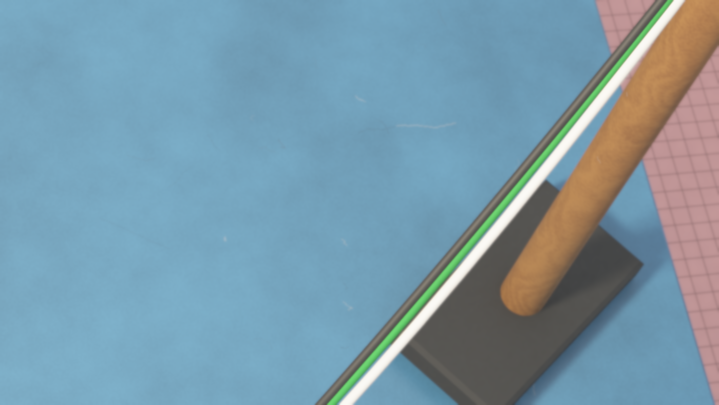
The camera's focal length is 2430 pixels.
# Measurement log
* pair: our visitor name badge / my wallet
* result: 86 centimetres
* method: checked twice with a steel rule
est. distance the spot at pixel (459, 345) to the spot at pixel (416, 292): 26 centimetres
